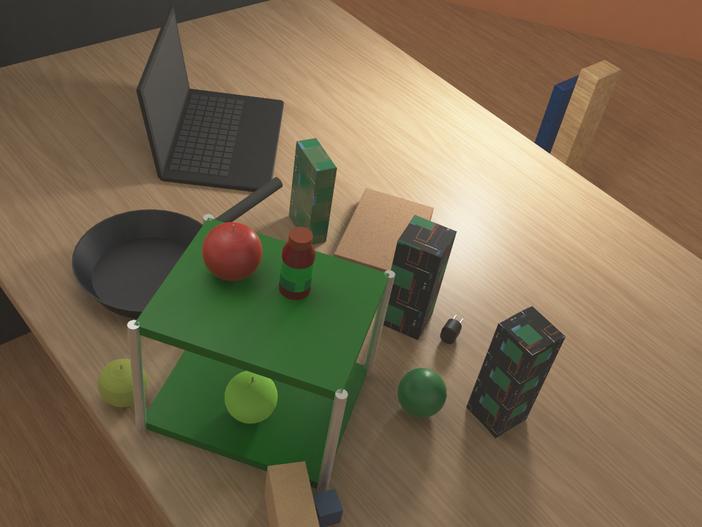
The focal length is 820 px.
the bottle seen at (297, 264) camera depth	40.6 inches.
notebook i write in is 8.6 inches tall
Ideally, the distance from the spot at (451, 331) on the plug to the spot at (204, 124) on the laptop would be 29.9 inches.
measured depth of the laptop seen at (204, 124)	66.1 inches.
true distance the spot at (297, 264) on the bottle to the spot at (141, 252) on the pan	18.7 inches.
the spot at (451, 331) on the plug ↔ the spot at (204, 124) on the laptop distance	27.6 inches.
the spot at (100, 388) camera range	45.4 inches.
